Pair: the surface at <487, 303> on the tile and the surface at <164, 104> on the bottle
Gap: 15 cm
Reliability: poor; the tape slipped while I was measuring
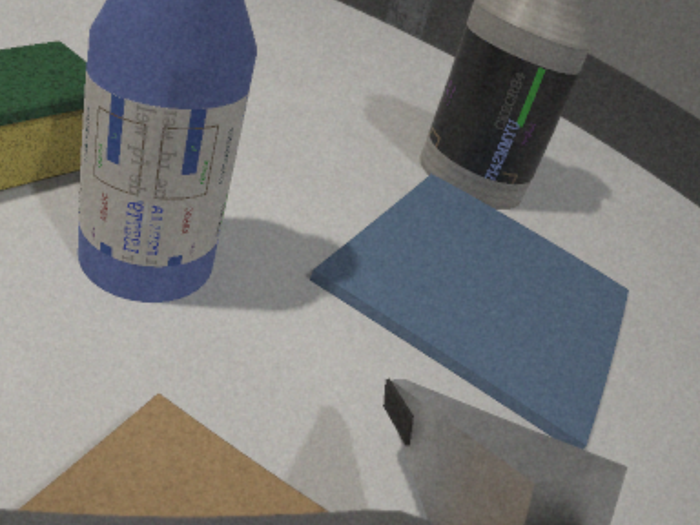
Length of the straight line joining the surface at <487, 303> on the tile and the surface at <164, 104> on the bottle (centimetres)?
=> 14 cm
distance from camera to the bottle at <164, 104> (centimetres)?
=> 14.4 cm
